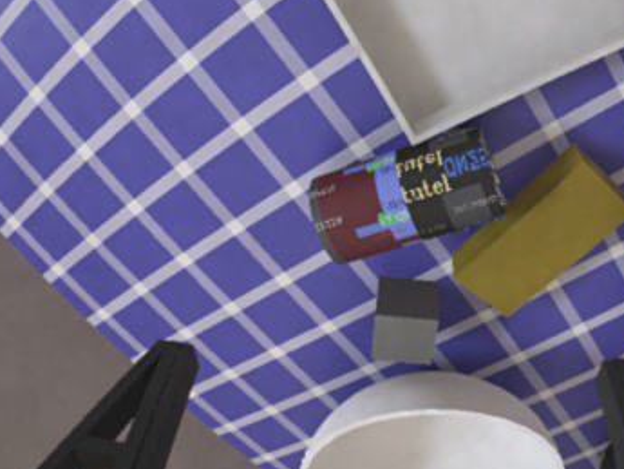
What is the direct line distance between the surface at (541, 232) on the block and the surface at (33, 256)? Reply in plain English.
Close to 9.1 in.
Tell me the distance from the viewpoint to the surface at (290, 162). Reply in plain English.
Roughly 8.8 in from the viewpoint.
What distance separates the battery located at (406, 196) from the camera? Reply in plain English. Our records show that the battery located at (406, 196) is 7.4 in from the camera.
It's 7.4 in, as stated.
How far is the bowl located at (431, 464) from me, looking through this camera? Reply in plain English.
That's 11.9 in.
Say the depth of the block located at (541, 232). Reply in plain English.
8 in.
